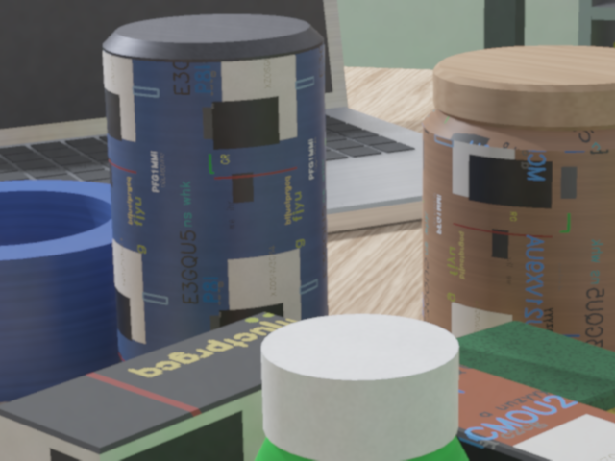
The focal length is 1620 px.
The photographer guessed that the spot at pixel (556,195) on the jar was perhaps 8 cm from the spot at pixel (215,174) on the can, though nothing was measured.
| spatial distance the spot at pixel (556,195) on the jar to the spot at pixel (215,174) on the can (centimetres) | 12 |
